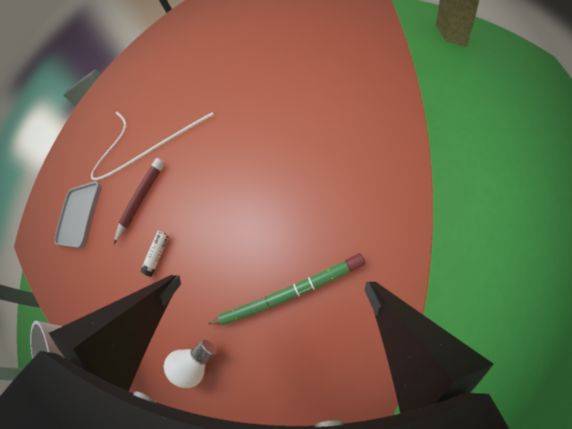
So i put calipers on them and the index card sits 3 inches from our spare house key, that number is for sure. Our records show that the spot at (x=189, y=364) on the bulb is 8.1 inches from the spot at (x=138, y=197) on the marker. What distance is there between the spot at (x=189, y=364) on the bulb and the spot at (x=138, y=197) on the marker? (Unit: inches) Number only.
8.1

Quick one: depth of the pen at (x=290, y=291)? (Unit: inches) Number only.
6.8

